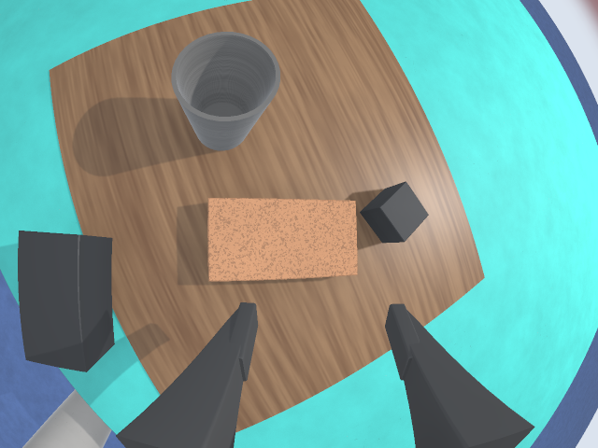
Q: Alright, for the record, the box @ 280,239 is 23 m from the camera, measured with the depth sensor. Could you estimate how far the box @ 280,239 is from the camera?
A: 23 m can't be right. It looks like about 23 centimeters.
